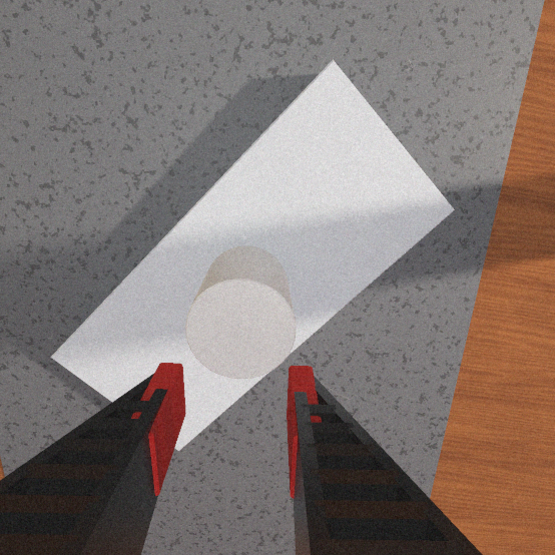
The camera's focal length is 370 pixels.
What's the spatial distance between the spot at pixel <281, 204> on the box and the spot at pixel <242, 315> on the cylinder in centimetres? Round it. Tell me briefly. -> ~7 cm
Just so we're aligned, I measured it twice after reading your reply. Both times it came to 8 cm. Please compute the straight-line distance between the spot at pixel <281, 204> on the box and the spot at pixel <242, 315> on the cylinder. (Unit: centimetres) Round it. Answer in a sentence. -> I get 8 cm.
